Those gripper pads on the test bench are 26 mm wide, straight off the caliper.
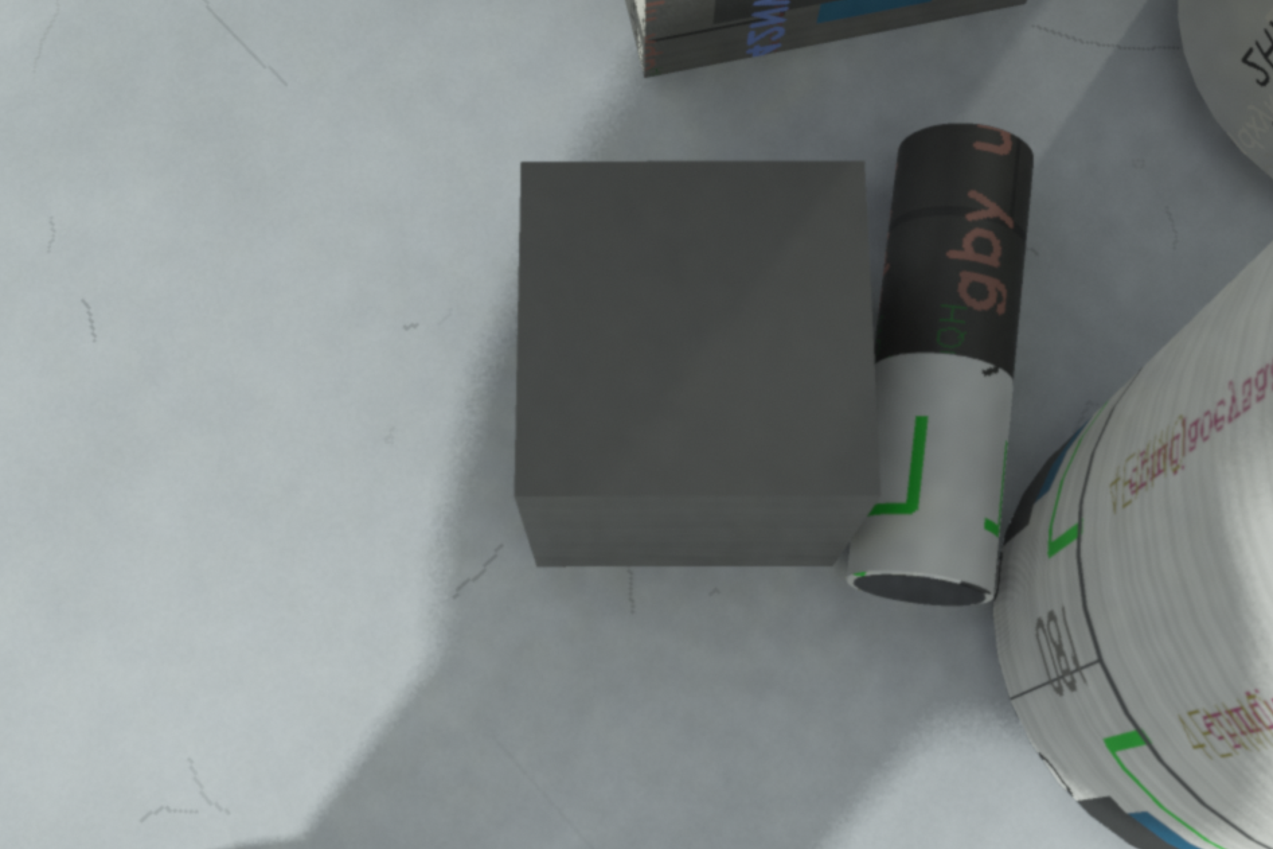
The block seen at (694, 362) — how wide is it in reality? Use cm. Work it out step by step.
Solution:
Depth ≈ 18.7 cm
Edges: (516, 363), (874, 363)
Apparent size = 874 - 516 = 358 px
Focal length ≈ 1490 px
Physical size = depth · apparent size / focal length = 18.7 · 358 / 1490 = 4.5 cm
